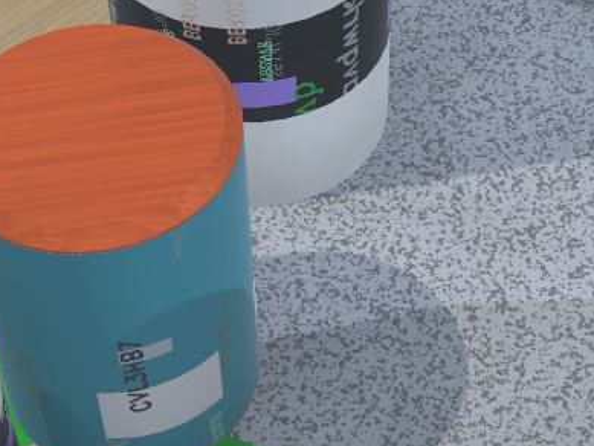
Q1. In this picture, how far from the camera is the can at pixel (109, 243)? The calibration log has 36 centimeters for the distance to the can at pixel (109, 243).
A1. 36 centimeters.

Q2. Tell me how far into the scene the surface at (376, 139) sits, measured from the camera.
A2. 51.8 centimeters.

